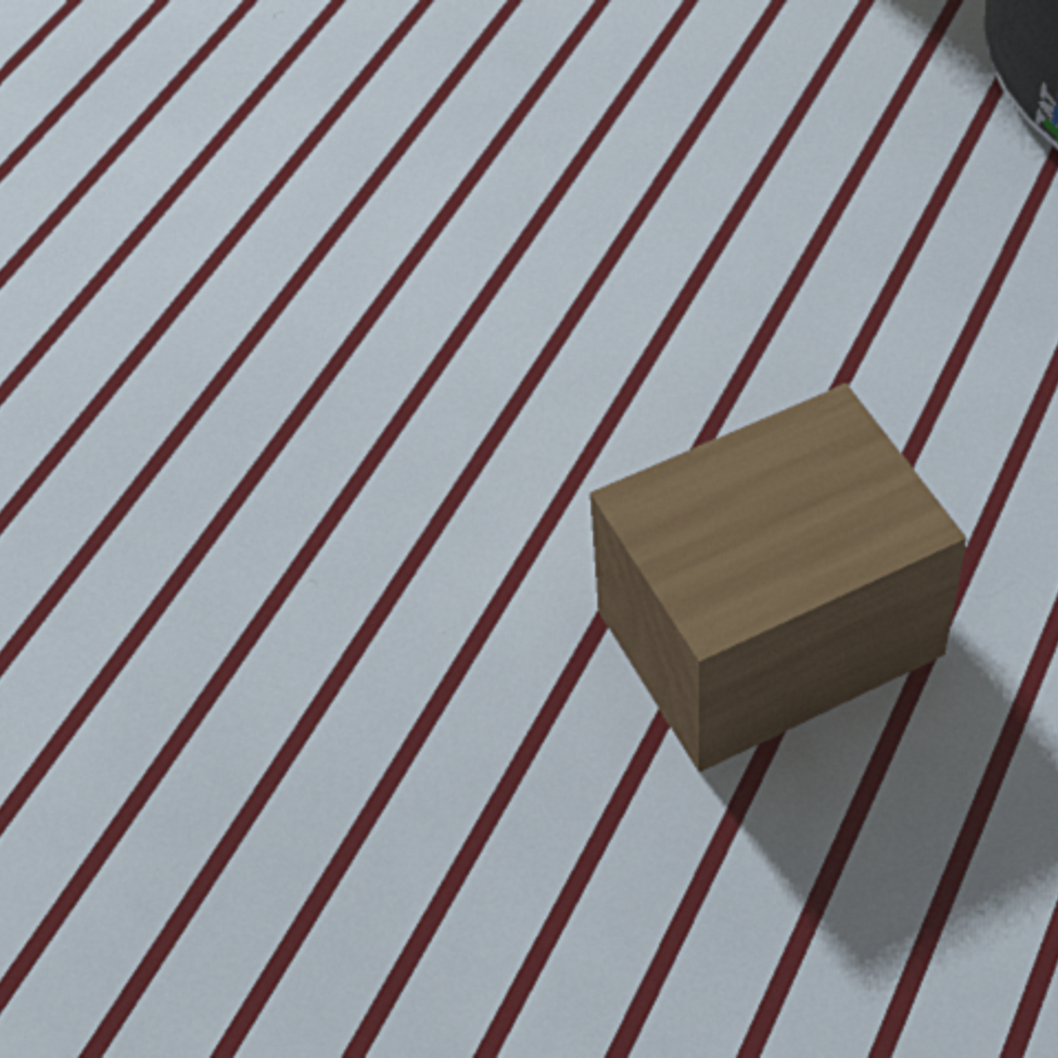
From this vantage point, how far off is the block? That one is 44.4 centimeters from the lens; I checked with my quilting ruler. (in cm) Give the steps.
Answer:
Depth = 44.4 cm (from the question)
There's nothing to calculate: the depth is 44.4 cm.
